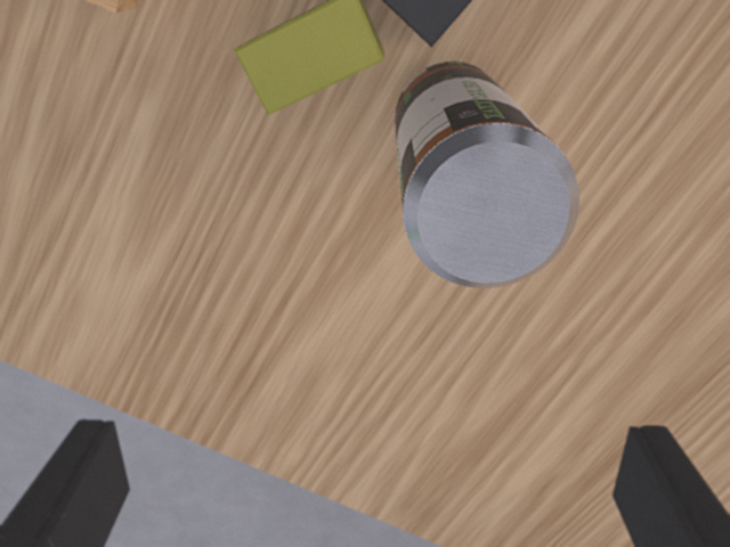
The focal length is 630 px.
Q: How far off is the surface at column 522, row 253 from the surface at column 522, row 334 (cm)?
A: 17.9
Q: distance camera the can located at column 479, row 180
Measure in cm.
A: 18.2
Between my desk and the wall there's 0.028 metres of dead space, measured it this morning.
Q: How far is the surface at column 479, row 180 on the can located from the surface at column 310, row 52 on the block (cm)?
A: 11.5
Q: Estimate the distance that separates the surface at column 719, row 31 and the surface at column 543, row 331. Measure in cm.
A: 17.2
